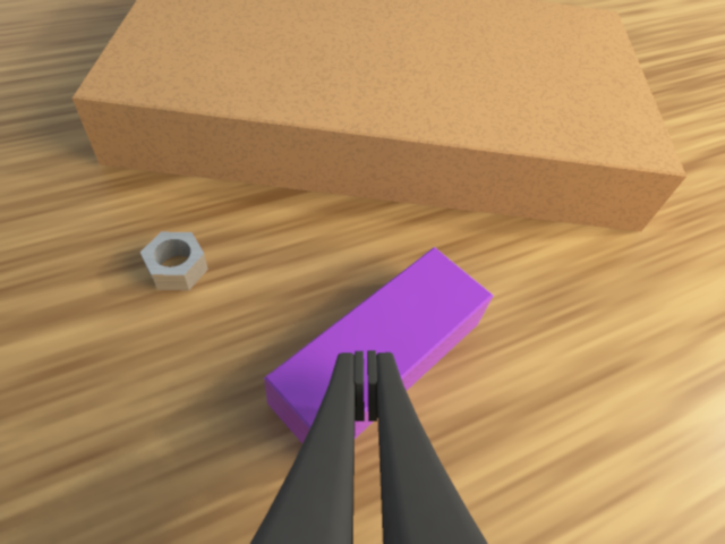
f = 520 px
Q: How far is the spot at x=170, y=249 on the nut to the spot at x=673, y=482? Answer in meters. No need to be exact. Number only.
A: 0.19
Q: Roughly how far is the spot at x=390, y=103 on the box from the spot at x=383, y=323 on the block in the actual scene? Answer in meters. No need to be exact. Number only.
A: 0.1
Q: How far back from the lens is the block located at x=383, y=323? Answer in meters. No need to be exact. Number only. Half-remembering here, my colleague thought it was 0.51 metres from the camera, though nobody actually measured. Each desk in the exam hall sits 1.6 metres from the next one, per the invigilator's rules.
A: 0.17
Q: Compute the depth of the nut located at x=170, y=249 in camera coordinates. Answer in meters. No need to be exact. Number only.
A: 0.2
